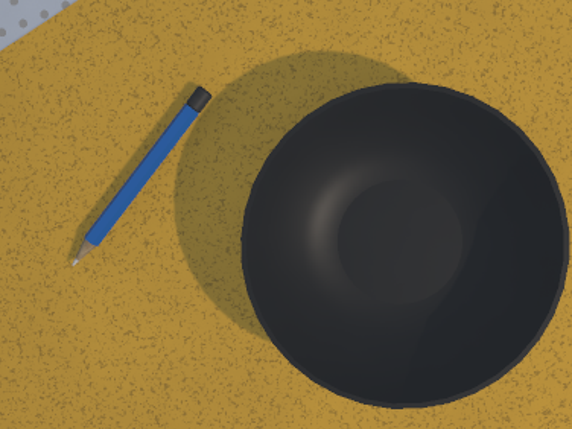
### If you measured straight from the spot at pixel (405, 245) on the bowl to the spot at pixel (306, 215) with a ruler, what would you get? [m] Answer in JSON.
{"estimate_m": 0.061}

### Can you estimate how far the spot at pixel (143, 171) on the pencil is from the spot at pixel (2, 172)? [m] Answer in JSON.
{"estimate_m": 0.09}

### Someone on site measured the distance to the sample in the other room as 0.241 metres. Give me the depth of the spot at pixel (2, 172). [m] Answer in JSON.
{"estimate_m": 0.471}

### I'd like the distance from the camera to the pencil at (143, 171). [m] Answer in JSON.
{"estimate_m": 0.452}

